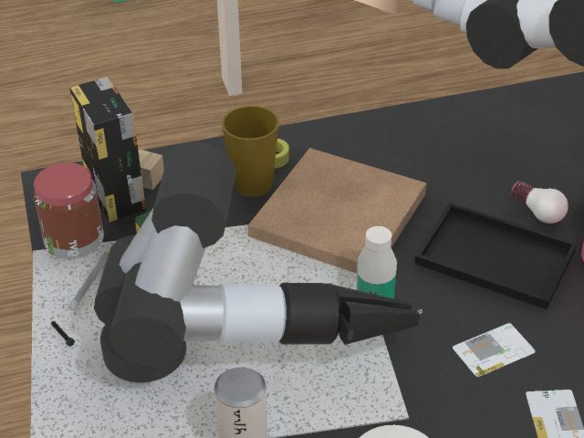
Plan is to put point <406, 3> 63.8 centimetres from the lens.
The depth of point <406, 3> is 357.8 centimetres.
